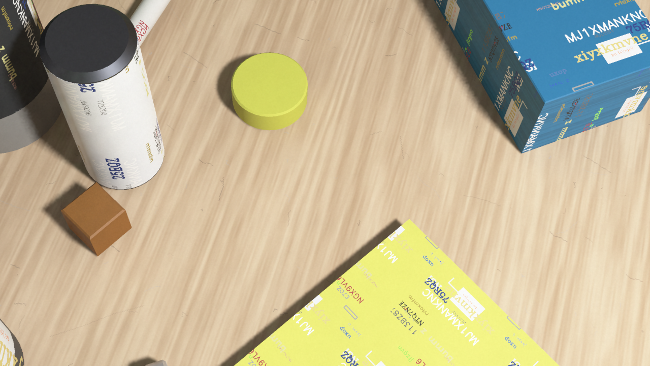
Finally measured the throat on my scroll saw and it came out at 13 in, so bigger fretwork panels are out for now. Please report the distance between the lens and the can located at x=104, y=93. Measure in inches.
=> 19.7
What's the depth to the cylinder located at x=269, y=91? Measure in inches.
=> 24.4
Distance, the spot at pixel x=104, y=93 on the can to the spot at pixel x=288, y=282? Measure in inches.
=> 6.6
